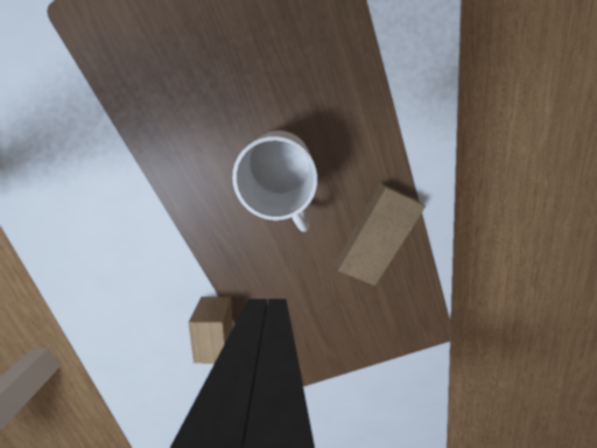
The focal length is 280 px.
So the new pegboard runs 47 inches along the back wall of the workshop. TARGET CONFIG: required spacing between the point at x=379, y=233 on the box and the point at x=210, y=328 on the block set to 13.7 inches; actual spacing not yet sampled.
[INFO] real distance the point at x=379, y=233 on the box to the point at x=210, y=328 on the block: 10.8 inches.
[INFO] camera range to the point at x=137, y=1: 12.4 inches.
